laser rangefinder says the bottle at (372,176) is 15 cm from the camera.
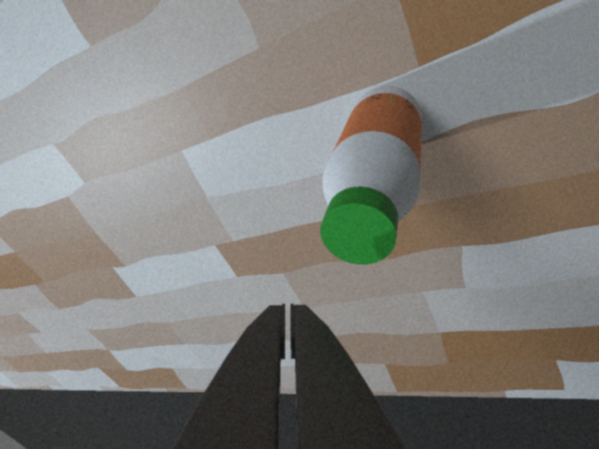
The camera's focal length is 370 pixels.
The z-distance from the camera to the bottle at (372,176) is 15 cm.
